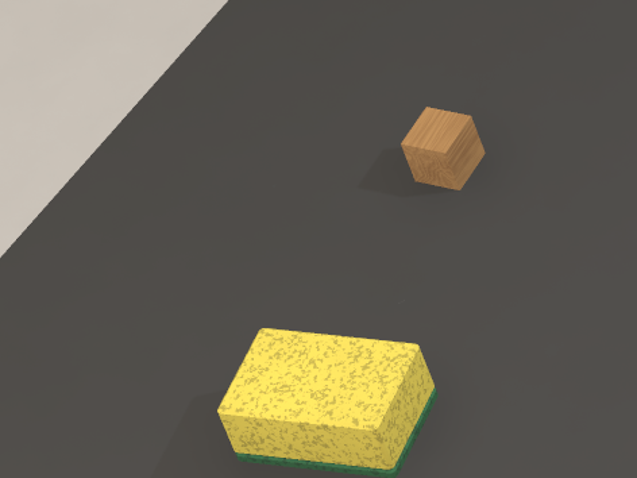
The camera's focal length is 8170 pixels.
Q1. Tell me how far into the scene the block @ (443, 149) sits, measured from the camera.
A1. 443 cm

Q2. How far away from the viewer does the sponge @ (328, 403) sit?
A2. 430 cm

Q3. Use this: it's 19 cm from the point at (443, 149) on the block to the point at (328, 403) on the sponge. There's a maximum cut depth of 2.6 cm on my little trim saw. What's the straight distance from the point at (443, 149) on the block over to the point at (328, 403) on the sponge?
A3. 19 cm

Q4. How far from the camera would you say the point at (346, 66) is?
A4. 437 cm

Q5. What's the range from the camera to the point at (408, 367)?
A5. 414 cm

